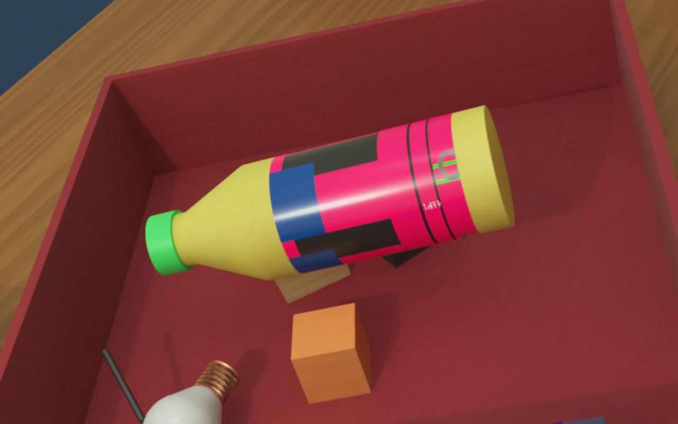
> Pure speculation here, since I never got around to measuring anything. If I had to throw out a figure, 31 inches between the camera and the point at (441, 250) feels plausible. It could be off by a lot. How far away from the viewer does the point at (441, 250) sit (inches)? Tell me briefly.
It's about 24 inches away.
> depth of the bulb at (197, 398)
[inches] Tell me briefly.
21 inches.
